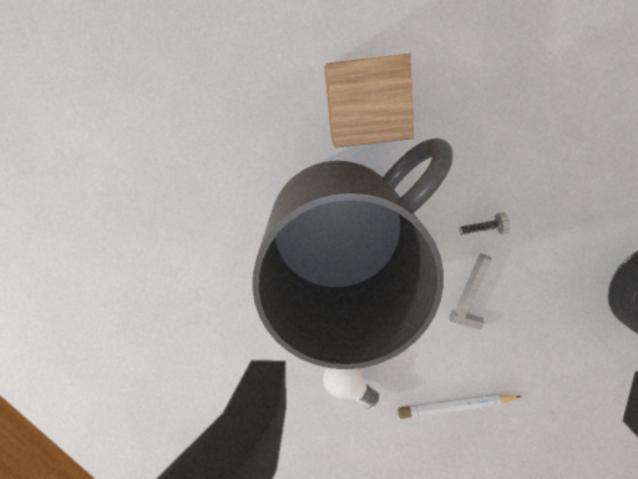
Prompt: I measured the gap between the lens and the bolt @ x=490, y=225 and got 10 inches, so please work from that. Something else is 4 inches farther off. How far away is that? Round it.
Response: 14 inches

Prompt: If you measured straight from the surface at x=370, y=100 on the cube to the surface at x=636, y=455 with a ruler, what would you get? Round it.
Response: roughly 13 inches

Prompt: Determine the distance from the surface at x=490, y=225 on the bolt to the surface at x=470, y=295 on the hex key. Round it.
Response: roughly 2 inches

